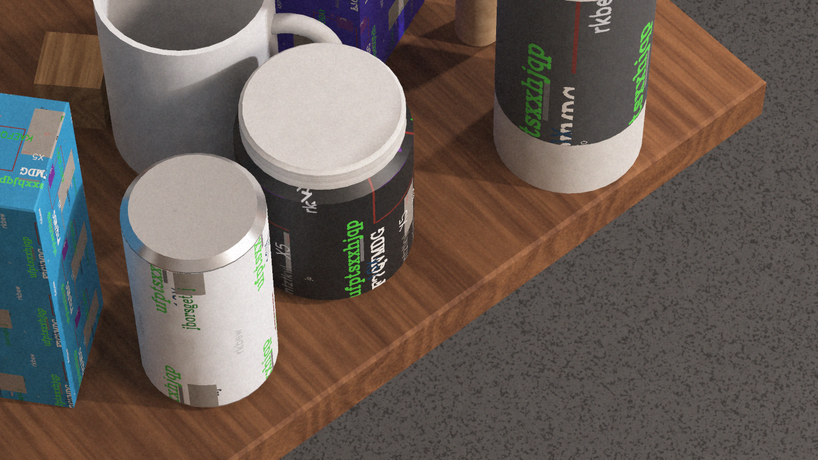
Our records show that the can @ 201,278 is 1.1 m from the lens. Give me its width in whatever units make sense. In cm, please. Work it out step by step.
Distance: about 110.0 cm (as stated)
Edge pixels: (131, 291), (272, 269)
Apparent span = sqrt((272 - 131)^2 + (291 - 269)^2) = 143 px
Focal length: about 2810 px
True span = distance * apparent span / focal length = 110.0 * 143 / 2810 = 5.6 cm
